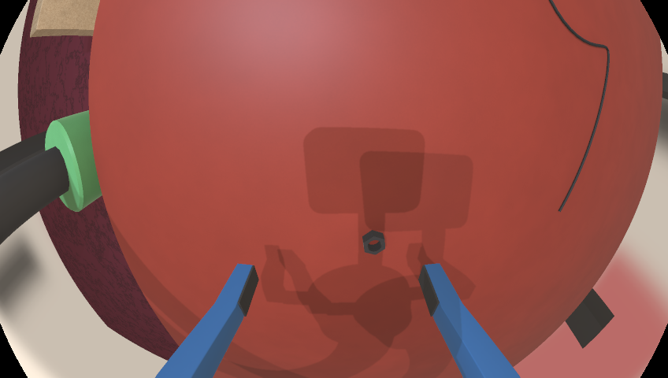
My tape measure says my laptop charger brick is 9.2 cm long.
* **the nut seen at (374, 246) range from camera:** 13.5 cm
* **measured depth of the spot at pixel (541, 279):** 17.4 cm
